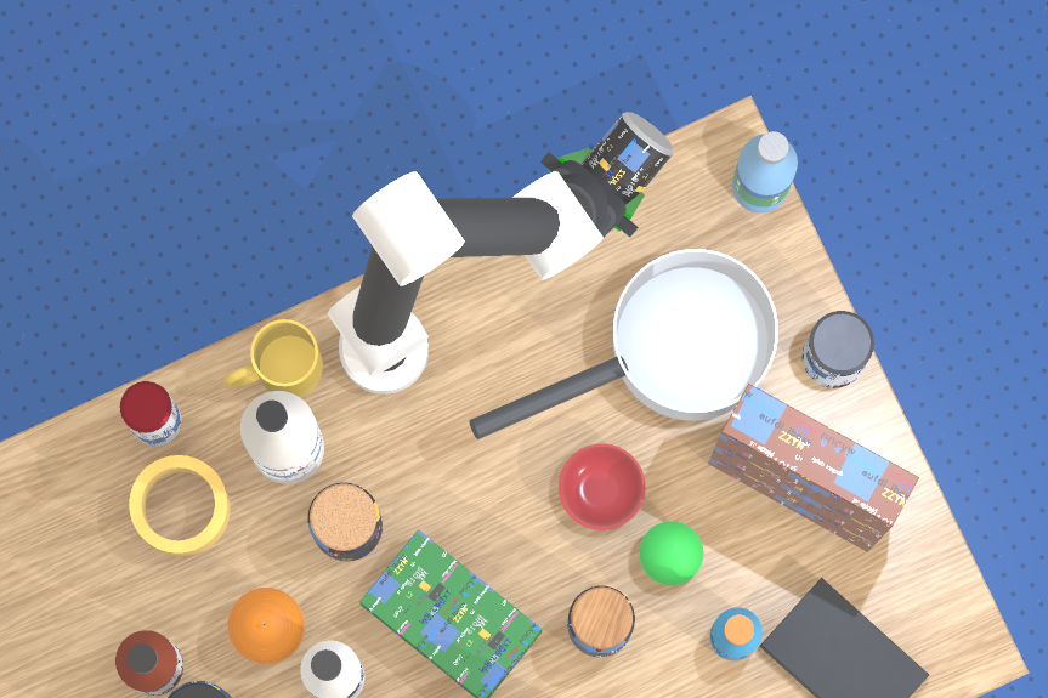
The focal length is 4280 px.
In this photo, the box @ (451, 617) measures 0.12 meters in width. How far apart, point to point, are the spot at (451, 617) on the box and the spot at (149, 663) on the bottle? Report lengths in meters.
I get 0.39 meters.
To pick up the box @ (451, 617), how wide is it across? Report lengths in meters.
0.12 meters
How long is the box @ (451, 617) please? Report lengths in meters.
It's 0.2 meters long.
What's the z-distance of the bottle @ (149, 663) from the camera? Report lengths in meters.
It's 5.33 meters away.
